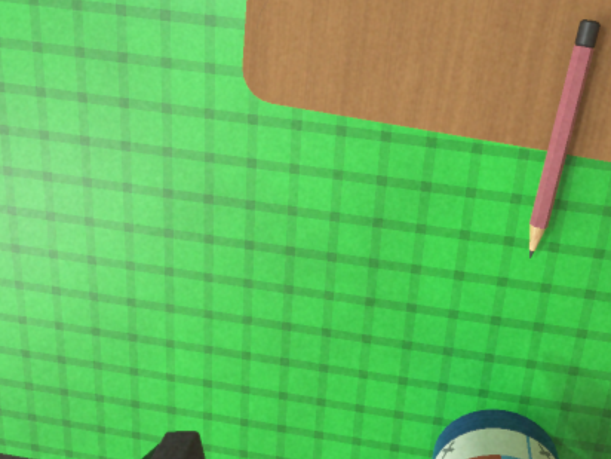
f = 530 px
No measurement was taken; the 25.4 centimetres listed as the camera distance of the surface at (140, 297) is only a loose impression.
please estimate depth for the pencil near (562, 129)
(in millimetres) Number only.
213
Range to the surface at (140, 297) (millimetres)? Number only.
318
